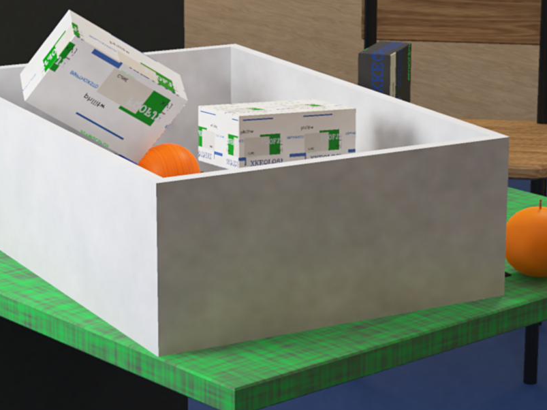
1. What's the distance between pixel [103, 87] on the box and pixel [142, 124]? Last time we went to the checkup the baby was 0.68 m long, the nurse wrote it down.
0.07 m
